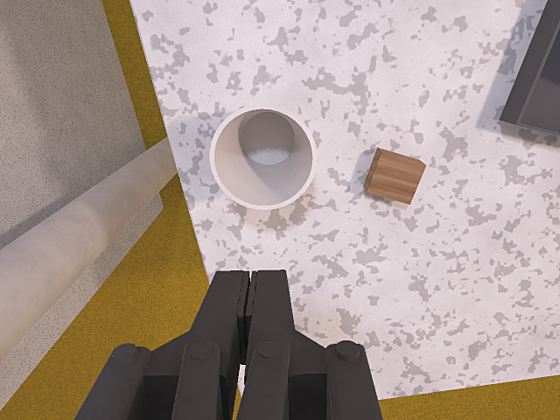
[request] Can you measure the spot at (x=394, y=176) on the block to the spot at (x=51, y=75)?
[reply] approximately 73.8 centimeters
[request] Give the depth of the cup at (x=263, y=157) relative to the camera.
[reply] approximately 35 centimeters
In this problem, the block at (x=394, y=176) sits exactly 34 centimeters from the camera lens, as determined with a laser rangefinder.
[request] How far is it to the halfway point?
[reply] 17 centimeters
